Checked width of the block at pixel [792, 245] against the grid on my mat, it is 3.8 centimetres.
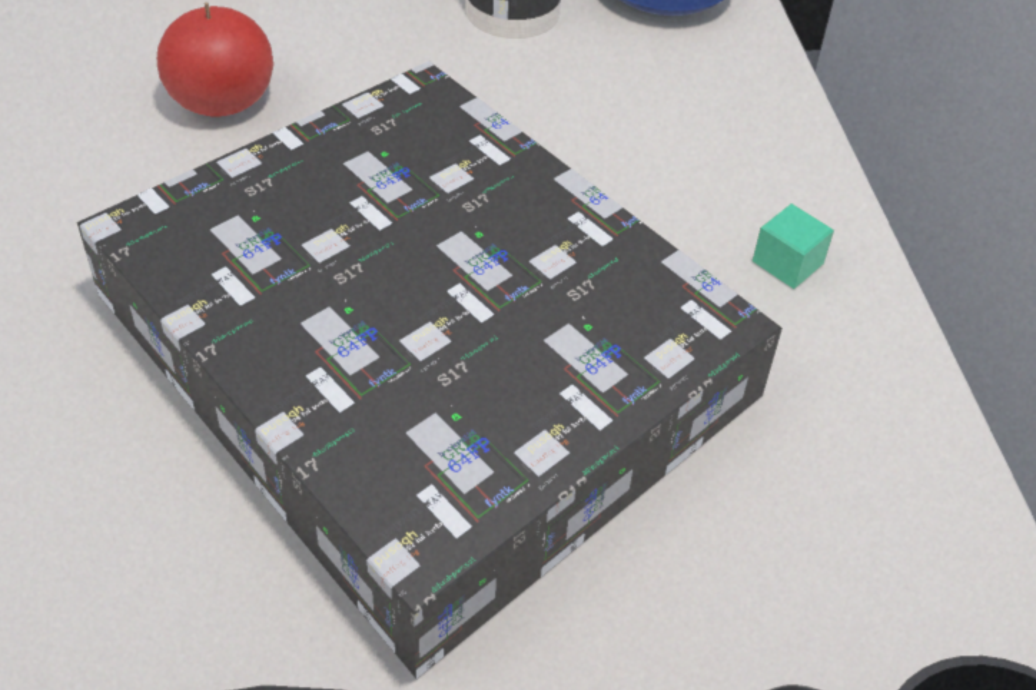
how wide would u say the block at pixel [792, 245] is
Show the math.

True size = 3.8 cm (as stated)
There's nothing to calculate: the width is 3.8 cm.
